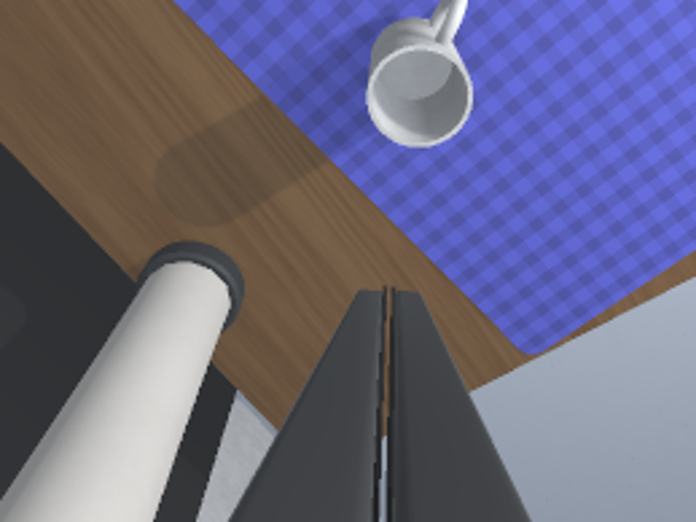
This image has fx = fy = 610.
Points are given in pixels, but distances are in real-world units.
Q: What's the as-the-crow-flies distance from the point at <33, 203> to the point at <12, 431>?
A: Roughly 10.7 inches
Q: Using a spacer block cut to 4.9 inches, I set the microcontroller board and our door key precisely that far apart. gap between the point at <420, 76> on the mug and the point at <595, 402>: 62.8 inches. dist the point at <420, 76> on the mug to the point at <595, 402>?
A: 62.8 inches
